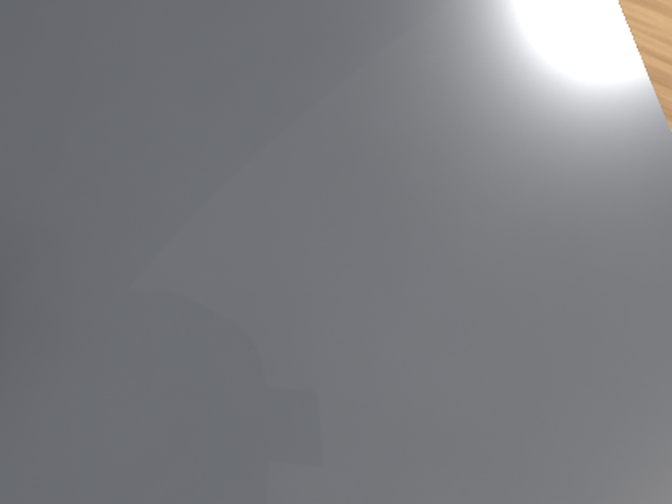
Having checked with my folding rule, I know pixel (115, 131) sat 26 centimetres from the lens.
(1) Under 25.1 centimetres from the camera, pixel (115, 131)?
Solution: No.
